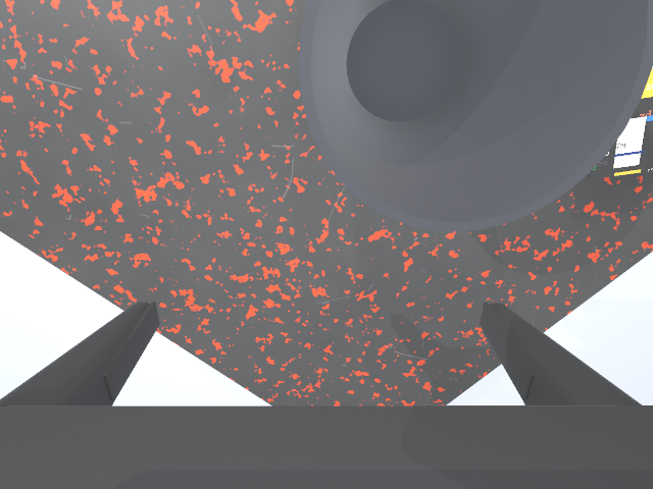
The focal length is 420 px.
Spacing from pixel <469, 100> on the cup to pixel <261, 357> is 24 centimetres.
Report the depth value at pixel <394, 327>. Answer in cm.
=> Depth: 32.4 centimetres.
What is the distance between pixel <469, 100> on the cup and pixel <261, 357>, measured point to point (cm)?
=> The answer is 24 centimetres.
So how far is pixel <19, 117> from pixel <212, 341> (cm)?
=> 19.9 centimetres
